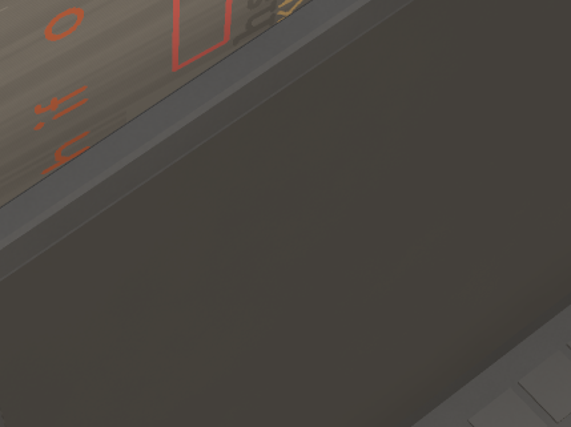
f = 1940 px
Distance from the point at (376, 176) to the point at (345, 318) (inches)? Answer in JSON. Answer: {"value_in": 2}
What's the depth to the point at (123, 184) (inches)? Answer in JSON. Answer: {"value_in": 14.4}
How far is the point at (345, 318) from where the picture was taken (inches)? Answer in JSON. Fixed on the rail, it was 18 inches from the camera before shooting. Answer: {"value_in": 18}
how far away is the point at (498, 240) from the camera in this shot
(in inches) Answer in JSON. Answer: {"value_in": 19.2}
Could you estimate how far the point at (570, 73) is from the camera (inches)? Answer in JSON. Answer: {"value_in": 17.9}
